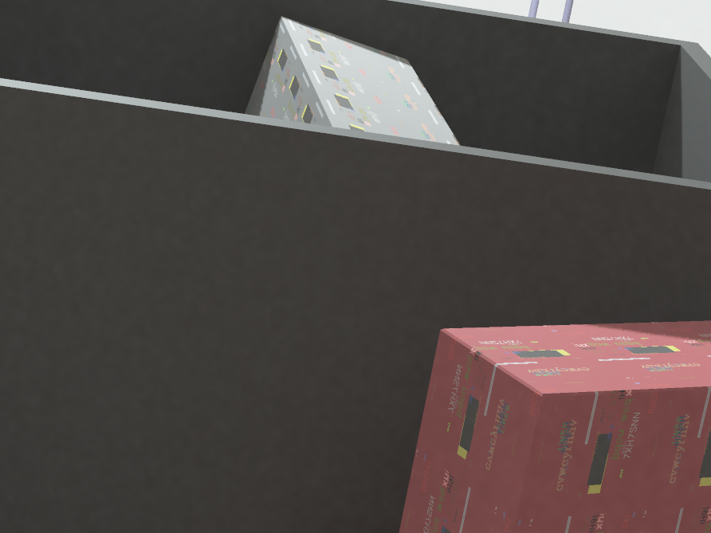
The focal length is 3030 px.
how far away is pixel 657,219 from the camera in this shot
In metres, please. About 1.161 m from the camera.
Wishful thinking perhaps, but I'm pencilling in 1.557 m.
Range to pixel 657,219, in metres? It's about 1.161 m away.
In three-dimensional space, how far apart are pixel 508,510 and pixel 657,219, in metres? roughly 0.17 m
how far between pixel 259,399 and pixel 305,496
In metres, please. Somewhere around 0.045 m.
